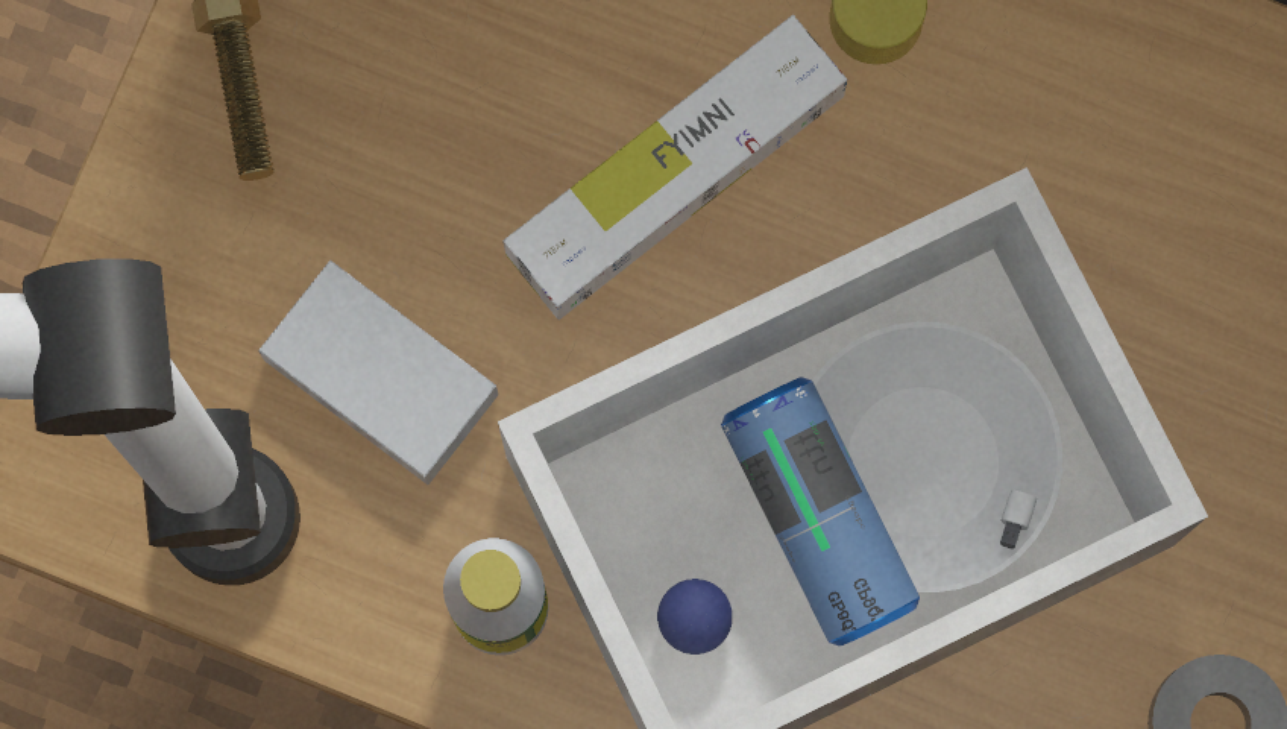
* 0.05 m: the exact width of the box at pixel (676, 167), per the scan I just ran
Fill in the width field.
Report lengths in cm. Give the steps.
Real span ≈ 5.0 cm (given)
Answer: 5.0 cm
